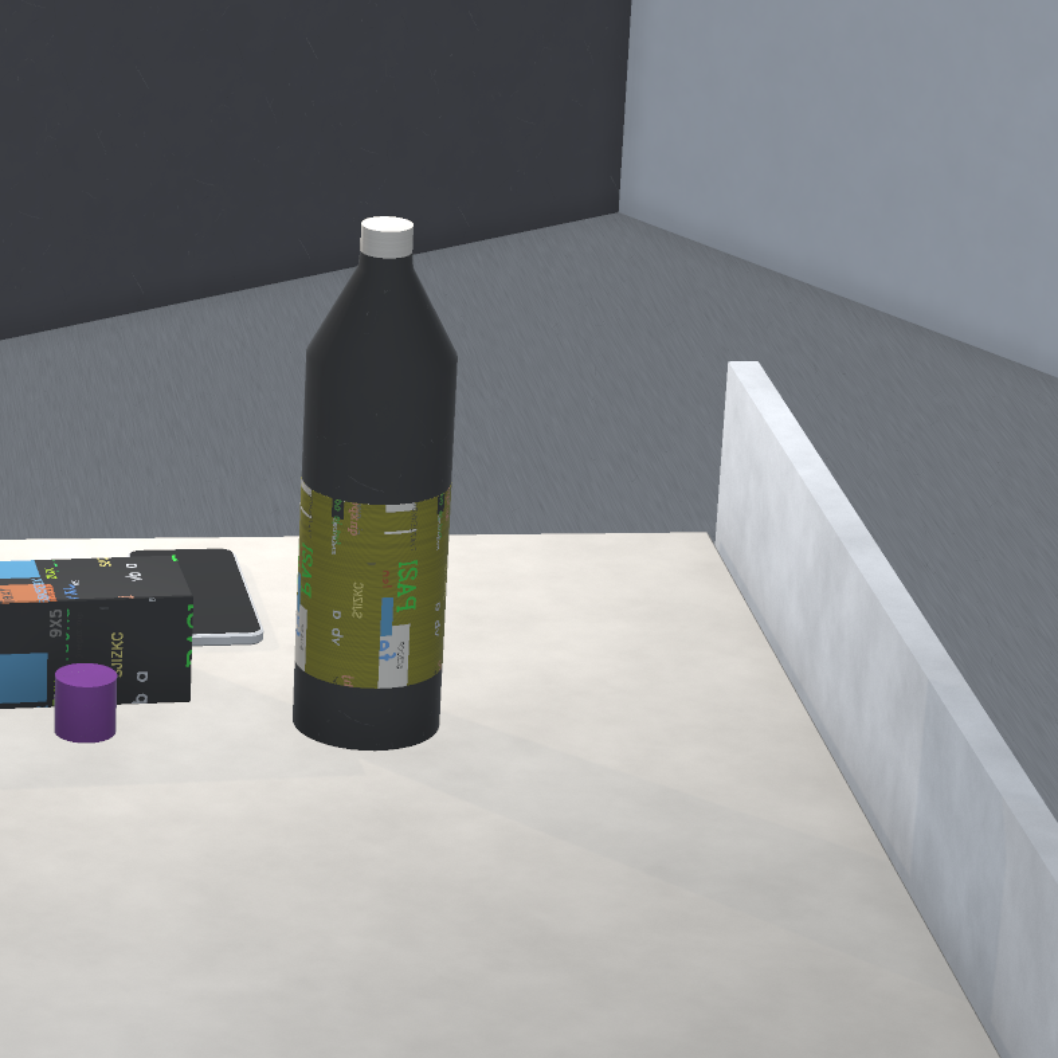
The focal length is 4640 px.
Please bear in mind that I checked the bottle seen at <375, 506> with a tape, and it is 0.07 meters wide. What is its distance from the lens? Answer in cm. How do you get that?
Actual size = 7.0 cm (as stated)
Edges: (301, 479), (450, 487)
Size in pixels = sqrt((450 - 301)^2 + (487 - 479)^2) = 149 px
Depth = focal length * actual size / size in pixels = 4640 * 7.0 / 149 = 218.0 cm
